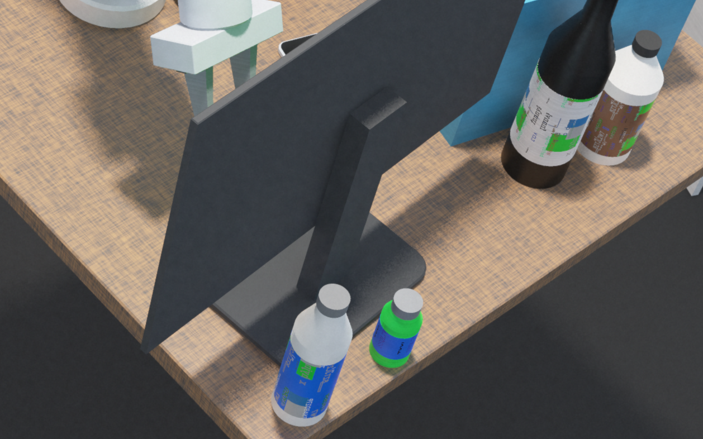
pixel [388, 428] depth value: 3.09 m
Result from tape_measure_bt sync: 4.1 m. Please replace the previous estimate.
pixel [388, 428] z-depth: 4.1 m
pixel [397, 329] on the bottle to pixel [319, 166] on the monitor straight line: 0.27 m
